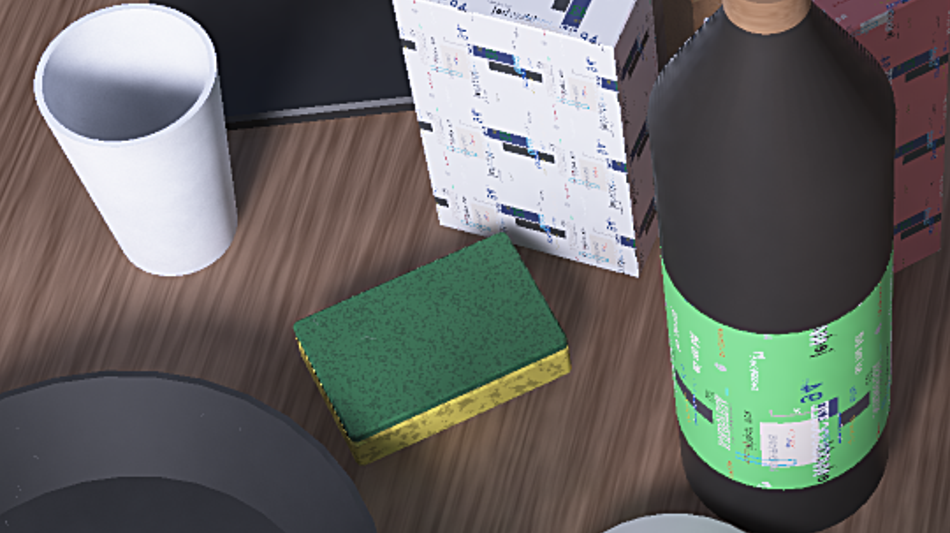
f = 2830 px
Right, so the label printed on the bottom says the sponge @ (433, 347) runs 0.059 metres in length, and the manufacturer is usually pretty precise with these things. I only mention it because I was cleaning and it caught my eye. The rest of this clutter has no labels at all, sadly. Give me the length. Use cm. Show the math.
Real span ≈ 5.9 cm (from the question)
Answer: 5.9 cm
